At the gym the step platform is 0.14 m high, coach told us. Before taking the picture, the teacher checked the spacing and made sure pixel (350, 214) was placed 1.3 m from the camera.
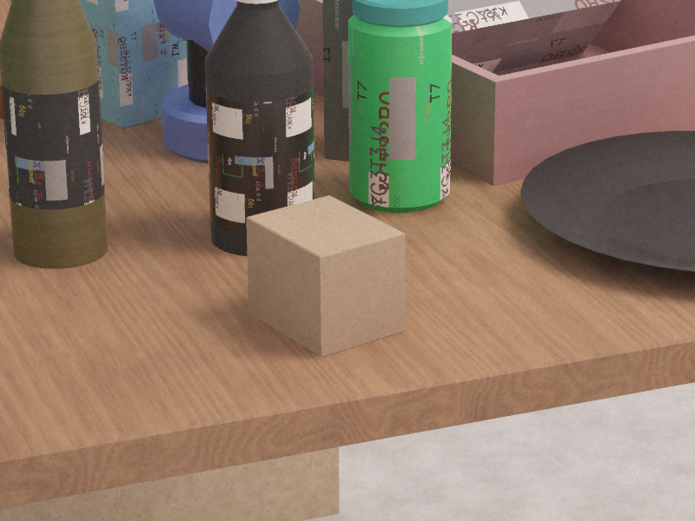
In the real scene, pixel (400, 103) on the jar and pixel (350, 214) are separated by 0.161 m, point to point.
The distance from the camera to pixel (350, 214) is 1.3 m.
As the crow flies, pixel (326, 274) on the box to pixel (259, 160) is 0.157 m.
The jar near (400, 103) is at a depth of 1.438 m.
